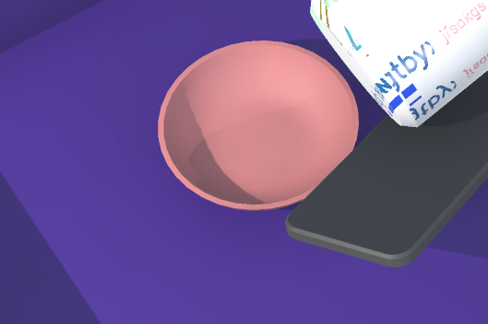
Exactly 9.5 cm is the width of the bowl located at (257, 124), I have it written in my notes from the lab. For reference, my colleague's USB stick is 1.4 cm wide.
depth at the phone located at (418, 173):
71.6 cm.
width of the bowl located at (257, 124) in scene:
9.5 cm.
